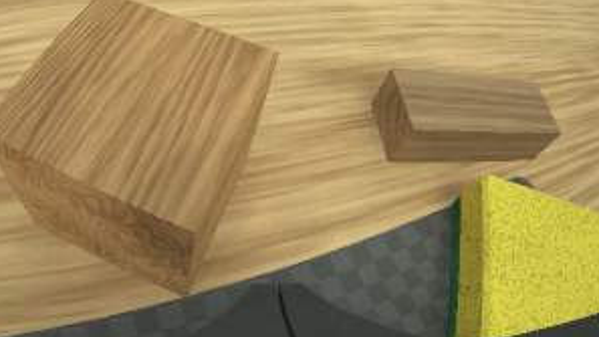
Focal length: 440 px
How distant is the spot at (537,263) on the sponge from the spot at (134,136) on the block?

149mm

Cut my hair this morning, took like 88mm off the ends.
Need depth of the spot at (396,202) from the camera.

184mm

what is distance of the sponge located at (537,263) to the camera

154mm

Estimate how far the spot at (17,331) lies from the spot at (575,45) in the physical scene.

400mm

